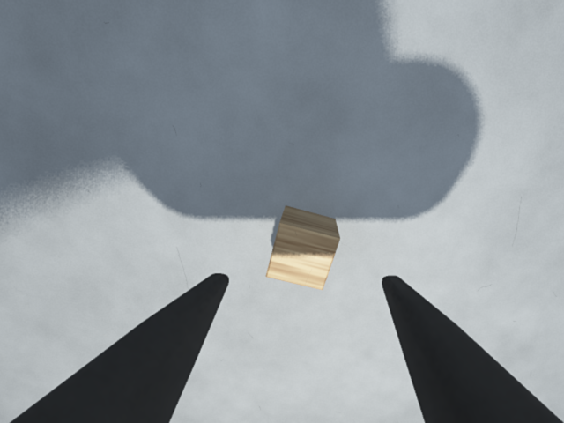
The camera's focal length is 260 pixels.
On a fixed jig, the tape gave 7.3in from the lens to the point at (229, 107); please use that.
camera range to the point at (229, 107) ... 7.3in.
